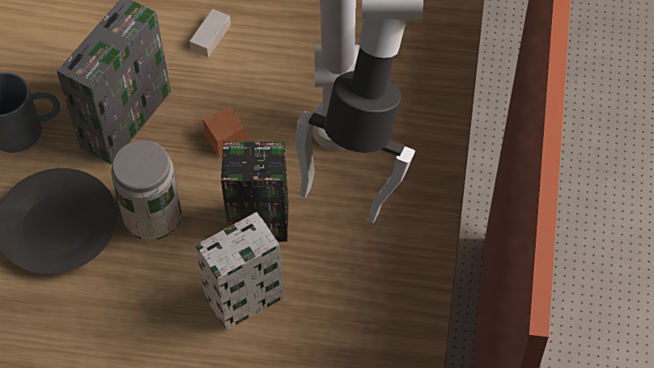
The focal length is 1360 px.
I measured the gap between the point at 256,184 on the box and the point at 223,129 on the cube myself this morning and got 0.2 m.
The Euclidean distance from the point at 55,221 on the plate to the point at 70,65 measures 0.2 m.
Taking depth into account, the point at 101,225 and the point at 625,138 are 1.4 m apart.
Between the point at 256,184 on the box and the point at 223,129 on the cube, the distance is 0.2 m.
